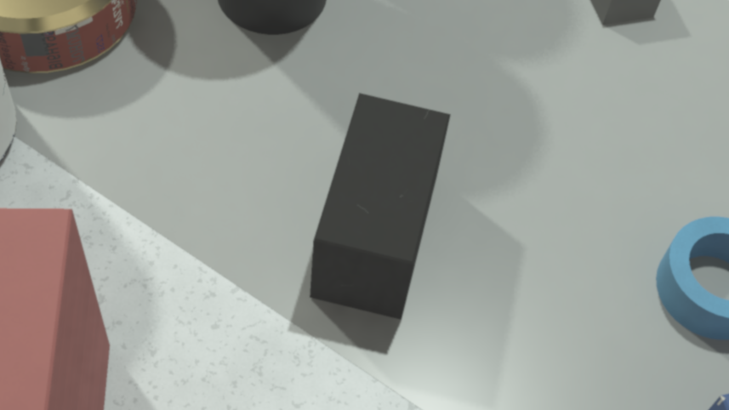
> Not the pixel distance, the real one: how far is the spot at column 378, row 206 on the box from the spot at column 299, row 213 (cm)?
6cm
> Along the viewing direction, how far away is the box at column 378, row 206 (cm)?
42.3cm
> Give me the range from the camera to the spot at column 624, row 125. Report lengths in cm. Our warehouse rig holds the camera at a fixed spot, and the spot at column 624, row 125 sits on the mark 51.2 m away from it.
It looks closer to 51.2cm, so I'd double-check that 51.2 m.
